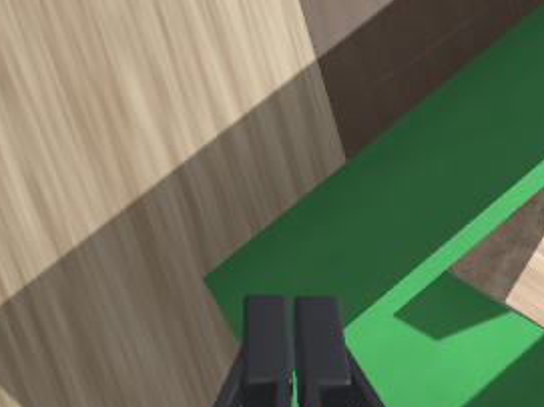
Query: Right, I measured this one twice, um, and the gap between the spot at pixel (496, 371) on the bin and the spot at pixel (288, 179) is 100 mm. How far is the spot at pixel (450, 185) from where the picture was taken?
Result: approximately 147 mm
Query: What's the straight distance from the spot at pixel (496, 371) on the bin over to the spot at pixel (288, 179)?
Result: 100 mm
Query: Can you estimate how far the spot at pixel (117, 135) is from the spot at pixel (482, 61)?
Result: approximately 112 mm
